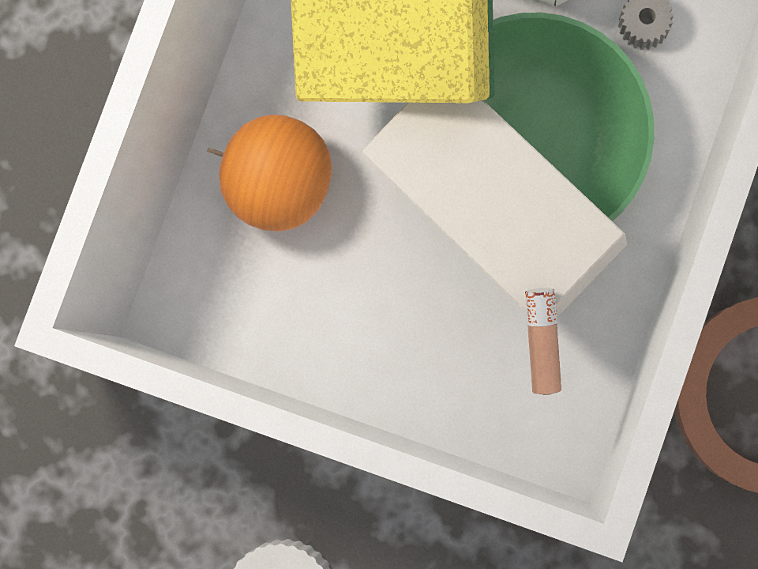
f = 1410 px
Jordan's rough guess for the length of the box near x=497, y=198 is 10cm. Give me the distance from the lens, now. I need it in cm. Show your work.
True size ≈ 12.9 cm
Edge pixels: (403, 106), (587, 284)
Size in pixels = sqrt((587 - 403)^2 + (284 - 106)^2) = 256 px
Distance = focal length * true size / size in pixels = 1410 * 12.9 / 256 = 71.1 cm
